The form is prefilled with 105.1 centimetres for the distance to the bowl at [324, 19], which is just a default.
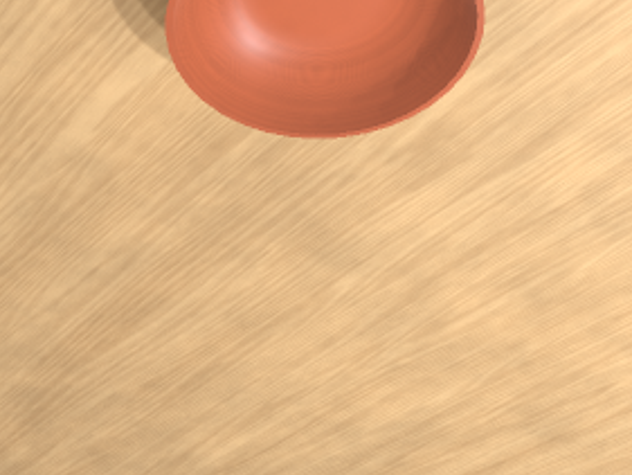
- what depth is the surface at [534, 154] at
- Approximately 54.7 centimetres
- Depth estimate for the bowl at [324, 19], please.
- Approximately 46 centimetres
